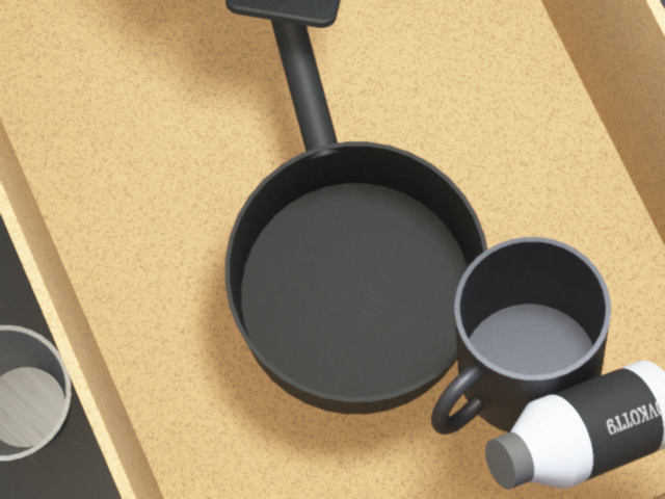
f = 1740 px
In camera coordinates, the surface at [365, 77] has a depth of 1.24 meters.
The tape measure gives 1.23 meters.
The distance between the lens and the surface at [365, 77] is 1.23 meters.
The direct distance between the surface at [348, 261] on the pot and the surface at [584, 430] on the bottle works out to 0.278 meters.
